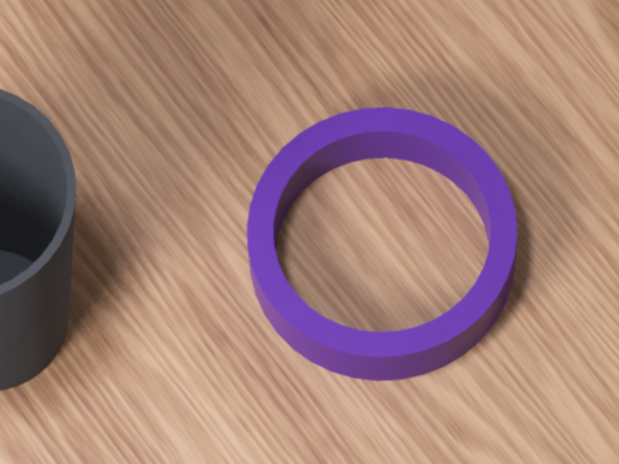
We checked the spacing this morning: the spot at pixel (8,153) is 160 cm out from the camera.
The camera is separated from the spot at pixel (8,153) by 160 cm.
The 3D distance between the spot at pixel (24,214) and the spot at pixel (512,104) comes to 21 cm.
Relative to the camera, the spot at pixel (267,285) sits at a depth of 164 cm.
